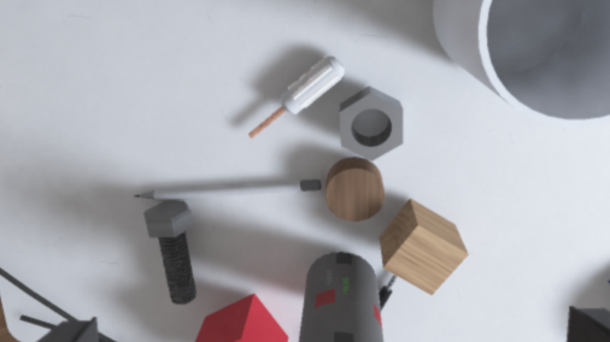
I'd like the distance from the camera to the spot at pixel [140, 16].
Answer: 28.8 cm
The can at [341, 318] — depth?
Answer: 27.4 cm
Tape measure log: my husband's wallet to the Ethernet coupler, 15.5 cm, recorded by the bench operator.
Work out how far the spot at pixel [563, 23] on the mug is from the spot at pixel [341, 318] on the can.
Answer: 21.5 cm
